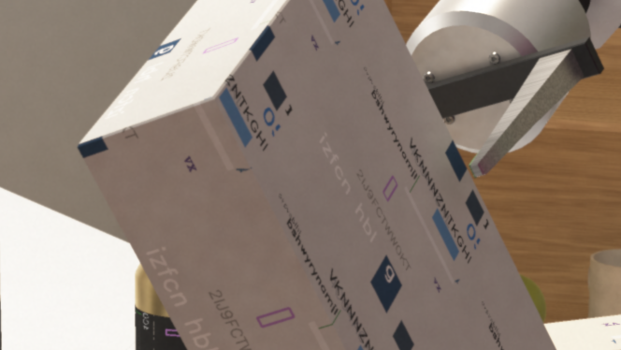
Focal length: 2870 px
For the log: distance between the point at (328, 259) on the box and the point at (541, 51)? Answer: Just about 8.1 inches.
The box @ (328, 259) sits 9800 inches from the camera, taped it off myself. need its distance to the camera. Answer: 9800 inches can't be right. It looks like about 41.4 inches.
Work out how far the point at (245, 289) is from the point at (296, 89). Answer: Close to 3.1 inches.
